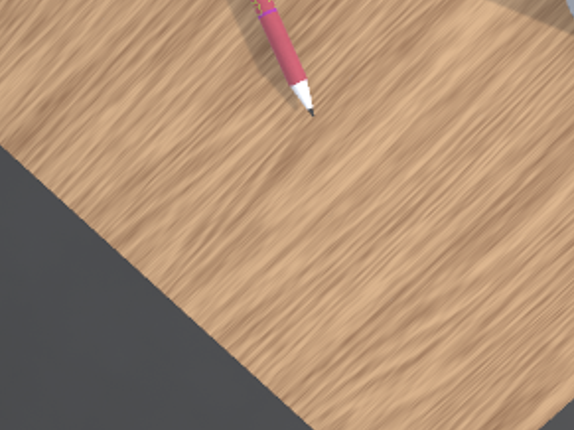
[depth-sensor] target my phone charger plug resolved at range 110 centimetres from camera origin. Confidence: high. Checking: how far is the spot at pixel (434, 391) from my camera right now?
Maybe 30.3 centimetres.

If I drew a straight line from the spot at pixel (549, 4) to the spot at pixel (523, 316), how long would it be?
I get 14.1 centimetres.

